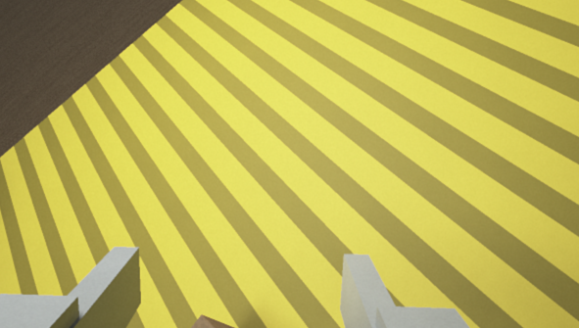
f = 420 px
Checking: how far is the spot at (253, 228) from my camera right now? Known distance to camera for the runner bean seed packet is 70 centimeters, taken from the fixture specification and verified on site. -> 33.1 centimeters.
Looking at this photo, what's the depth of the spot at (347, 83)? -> 37.1 centimeters.
